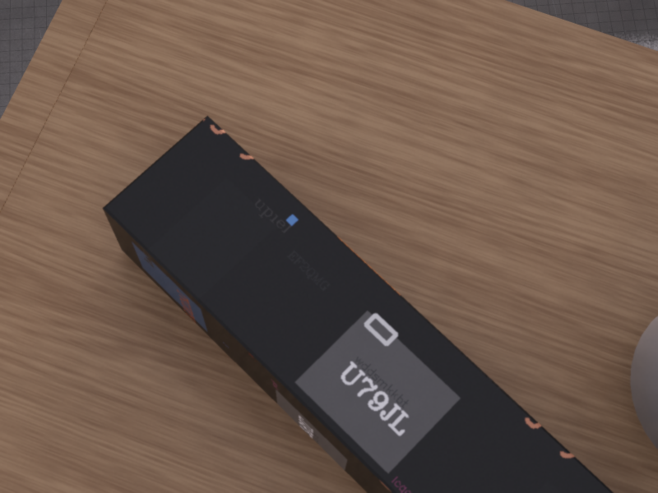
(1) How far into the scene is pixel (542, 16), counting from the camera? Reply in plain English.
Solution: Close to 42 centimetres.
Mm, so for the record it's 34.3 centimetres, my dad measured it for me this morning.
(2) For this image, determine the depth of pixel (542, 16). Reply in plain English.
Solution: 34.3 centimetres from the camera.
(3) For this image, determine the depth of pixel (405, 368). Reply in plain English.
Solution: It's 27.2 centimetres away.
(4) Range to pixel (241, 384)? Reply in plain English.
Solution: Depth: 30.4 centimetres.
